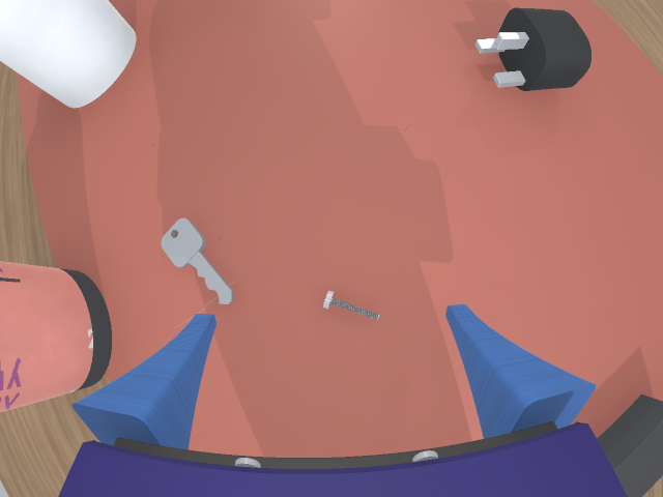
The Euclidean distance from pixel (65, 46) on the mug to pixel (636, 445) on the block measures 355 mm.
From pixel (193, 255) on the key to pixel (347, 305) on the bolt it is 72 mm.
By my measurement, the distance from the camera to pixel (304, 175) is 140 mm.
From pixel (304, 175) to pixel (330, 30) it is 85 mm.
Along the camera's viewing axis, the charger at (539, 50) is 106 mm out.
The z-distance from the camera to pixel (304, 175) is 140 mm.
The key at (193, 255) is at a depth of 136 mm.
